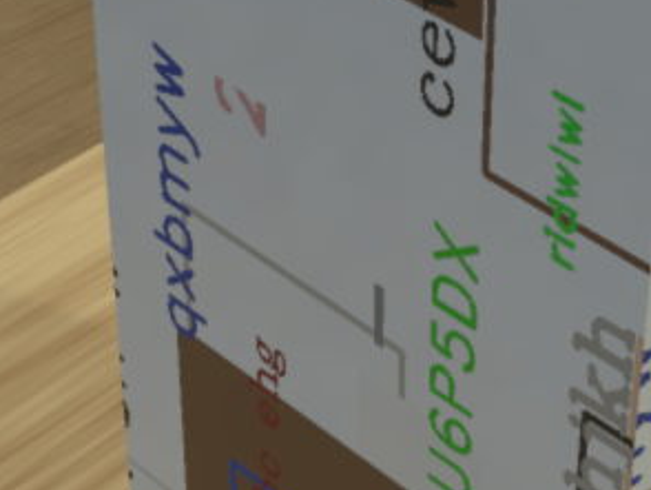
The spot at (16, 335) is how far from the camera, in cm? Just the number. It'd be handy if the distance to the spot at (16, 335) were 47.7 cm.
41.1

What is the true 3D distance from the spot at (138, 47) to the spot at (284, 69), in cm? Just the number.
3.1

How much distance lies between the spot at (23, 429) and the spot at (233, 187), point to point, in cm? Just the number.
12.1

